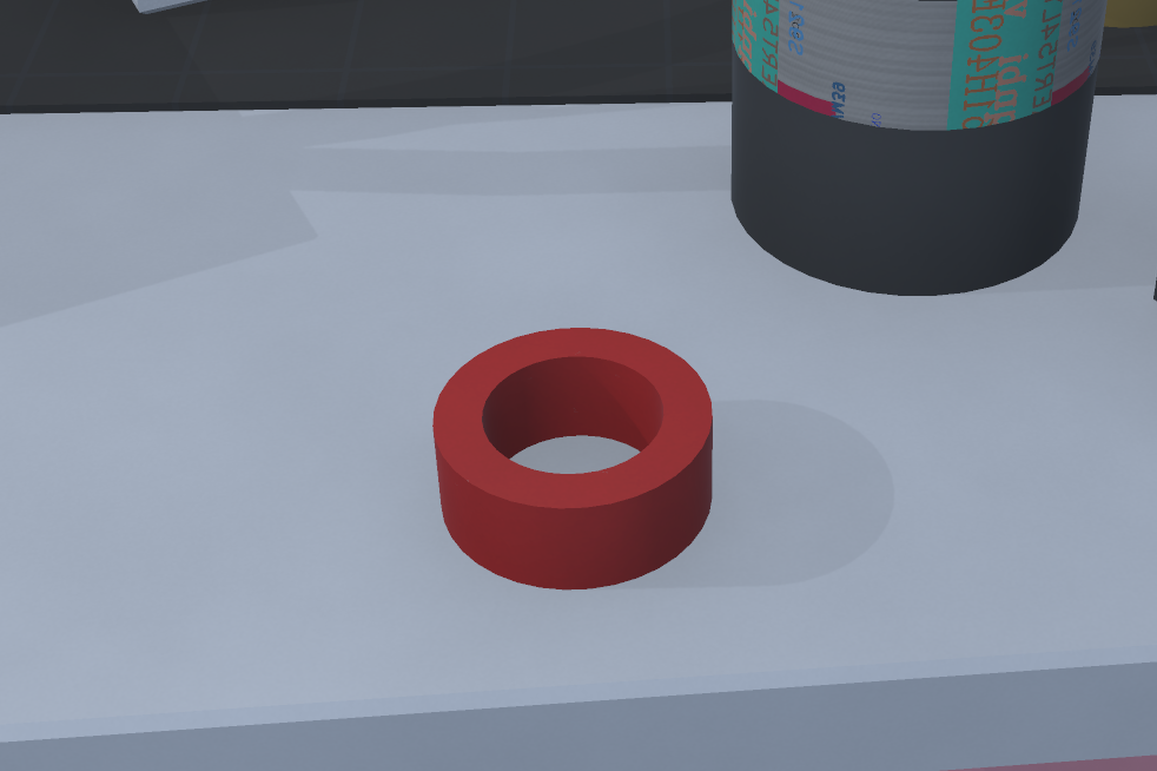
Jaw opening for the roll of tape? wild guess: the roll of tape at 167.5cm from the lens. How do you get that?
Depth: about 35.4 cm
Opposite edges: (436, 458), (712, 458)
Span in the image = 712 - 436 = 276 px
Focal length: about 2060 px
True span = depth * span in the image / focal length = 35.4 * 276 / 2060 = 4.7 cm
